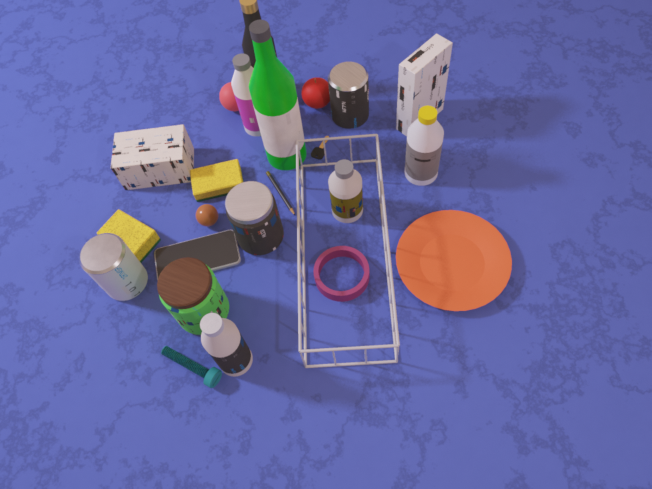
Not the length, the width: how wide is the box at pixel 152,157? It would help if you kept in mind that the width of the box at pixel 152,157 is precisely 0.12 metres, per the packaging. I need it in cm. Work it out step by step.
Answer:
True span ≈ 12.0 cm (your figure)
So the width is 12.0 cm.
